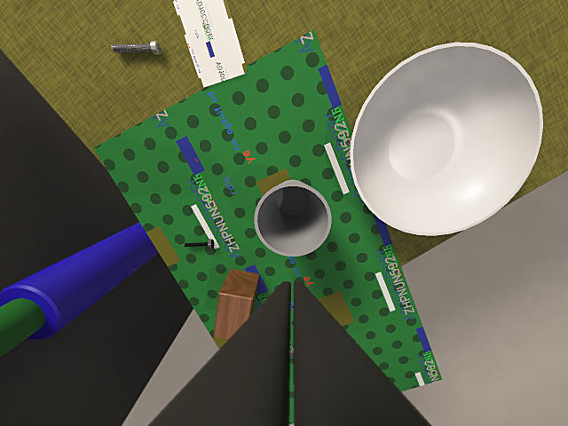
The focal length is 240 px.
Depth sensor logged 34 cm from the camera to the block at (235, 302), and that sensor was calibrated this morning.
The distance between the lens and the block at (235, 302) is 34 cm.
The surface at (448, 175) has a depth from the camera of 34.7 cm.
